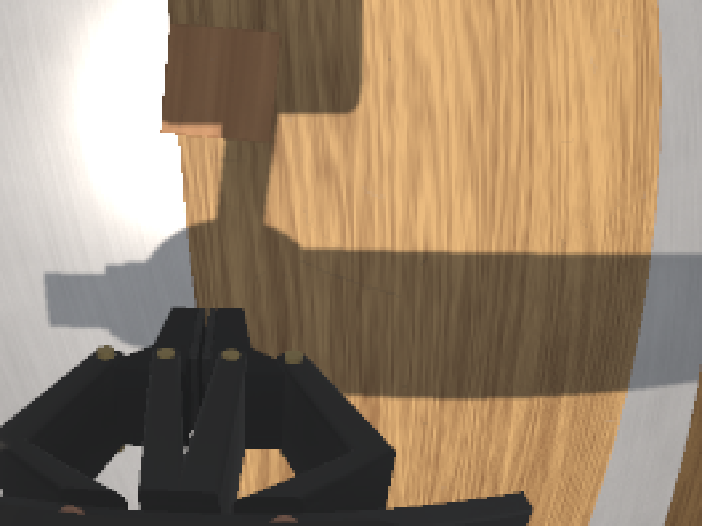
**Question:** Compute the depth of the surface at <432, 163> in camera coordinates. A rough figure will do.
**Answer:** 20 cm

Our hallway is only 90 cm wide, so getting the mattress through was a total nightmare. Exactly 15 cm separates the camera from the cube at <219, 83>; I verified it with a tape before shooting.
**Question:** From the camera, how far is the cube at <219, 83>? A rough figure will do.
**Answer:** 15 cm

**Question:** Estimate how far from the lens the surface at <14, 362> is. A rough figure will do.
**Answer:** 20 cm

